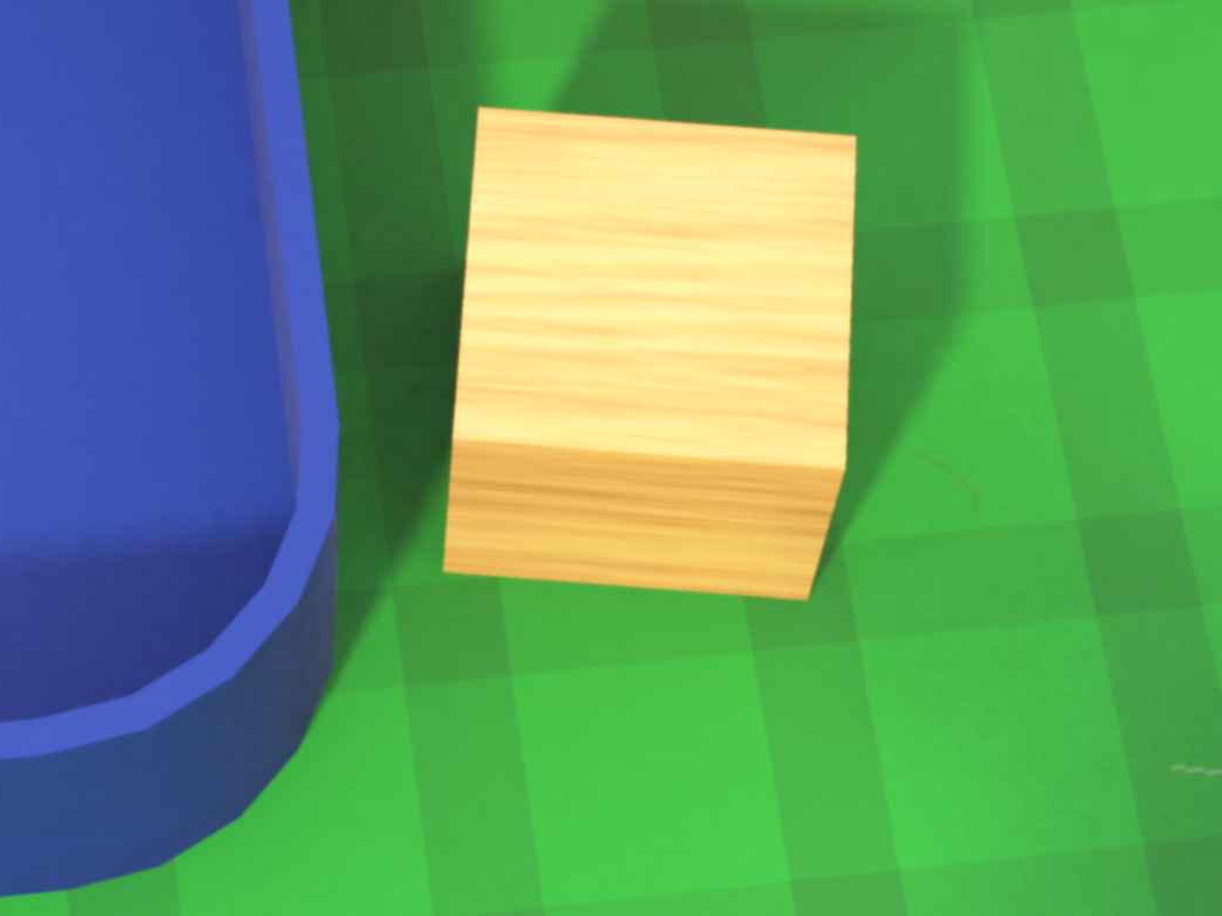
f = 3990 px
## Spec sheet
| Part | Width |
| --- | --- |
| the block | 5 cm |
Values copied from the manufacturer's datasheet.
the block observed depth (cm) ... 51
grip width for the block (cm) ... 5
